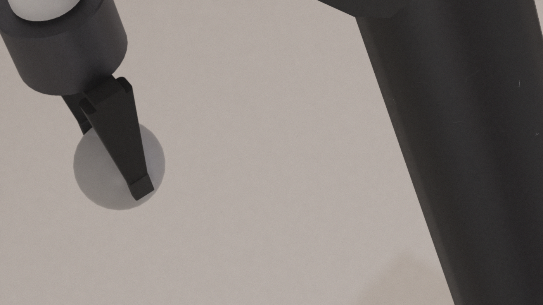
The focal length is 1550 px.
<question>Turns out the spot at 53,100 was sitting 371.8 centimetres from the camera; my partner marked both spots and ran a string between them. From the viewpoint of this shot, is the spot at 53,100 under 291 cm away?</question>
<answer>nope</answer>
